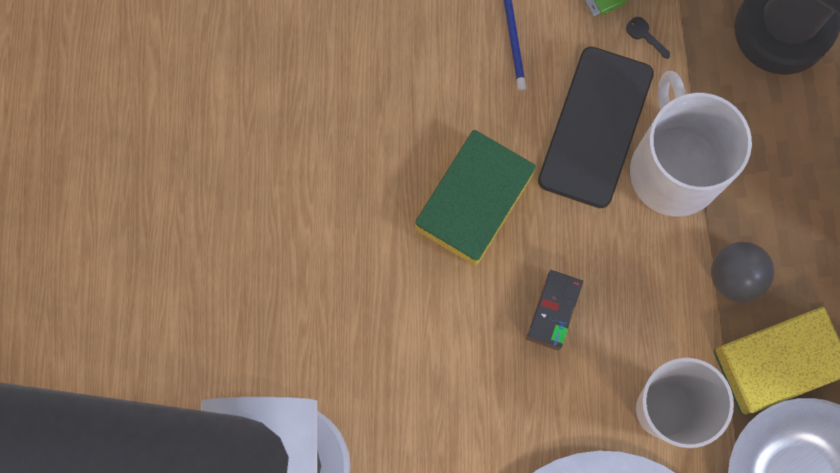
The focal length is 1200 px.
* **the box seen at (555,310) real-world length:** 2.8in
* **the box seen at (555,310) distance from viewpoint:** 44.1in
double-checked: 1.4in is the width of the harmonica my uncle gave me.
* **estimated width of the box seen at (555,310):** 1.3in
